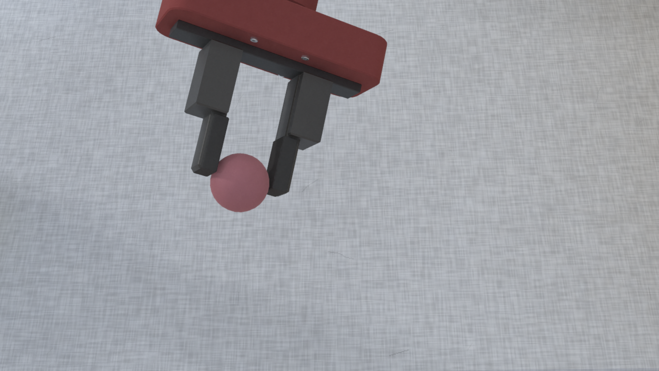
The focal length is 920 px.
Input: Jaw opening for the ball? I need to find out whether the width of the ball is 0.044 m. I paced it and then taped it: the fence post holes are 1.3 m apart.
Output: About 0.032 m.
